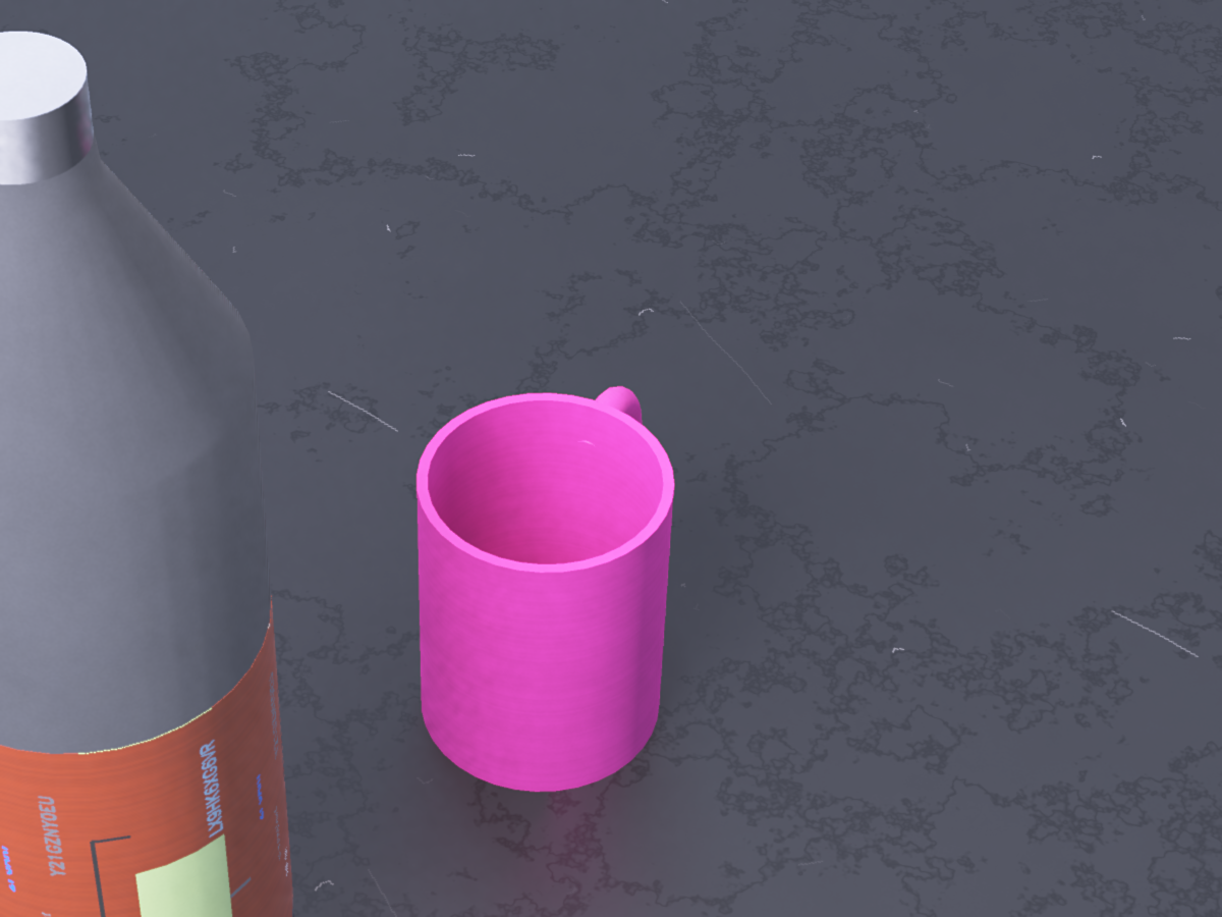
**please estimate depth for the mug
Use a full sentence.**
The depth of the mug is 0.786m.

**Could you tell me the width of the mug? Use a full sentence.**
In reality, the mug is 0.07m wide.

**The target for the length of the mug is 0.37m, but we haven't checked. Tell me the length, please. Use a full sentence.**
The true length of the mug, not its pixel size, is 0.118m.

